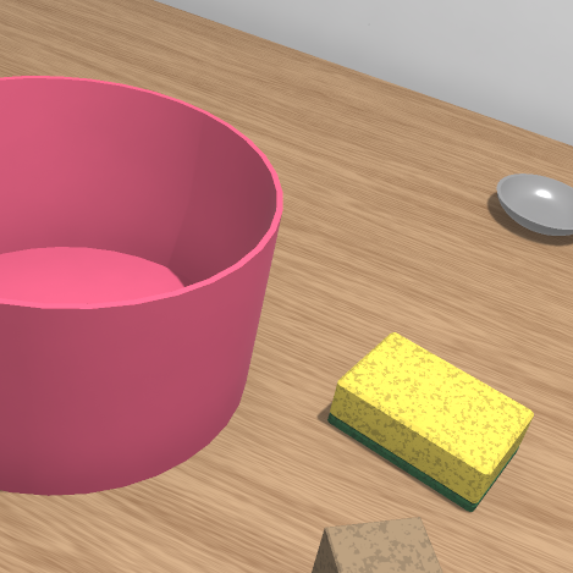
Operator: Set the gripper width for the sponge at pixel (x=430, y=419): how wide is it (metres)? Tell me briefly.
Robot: About 0.063 meters across.
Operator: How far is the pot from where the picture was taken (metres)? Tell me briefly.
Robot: I'd say 0.535 meters.
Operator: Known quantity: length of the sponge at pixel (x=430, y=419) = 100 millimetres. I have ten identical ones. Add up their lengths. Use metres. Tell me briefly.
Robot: It works out to 1 meter.
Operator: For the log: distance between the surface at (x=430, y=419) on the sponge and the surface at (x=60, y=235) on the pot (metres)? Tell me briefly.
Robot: I get 0.278 meters.
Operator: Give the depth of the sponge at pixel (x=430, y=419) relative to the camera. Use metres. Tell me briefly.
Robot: The camera is 0.478 meters from the sponge at pixel (x=430, y=419).
